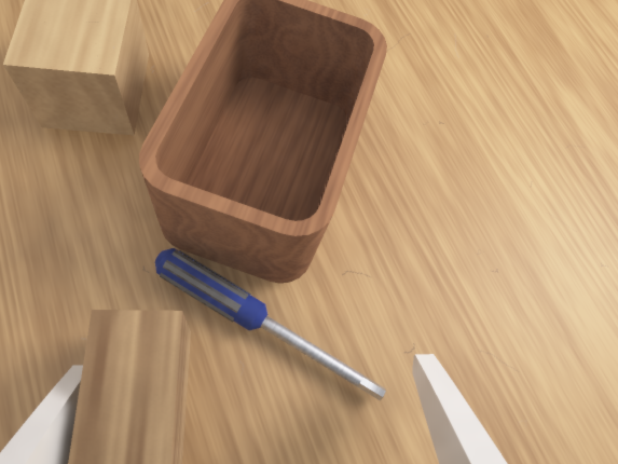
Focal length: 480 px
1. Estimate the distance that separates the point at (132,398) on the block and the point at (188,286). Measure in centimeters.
~5.1 cm
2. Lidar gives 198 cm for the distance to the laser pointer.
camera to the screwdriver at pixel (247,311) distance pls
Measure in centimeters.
~18.1 cm
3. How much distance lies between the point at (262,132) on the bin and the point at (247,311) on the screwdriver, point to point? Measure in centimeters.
~8.7 cm
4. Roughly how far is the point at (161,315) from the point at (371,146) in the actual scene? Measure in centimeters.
~13 cm
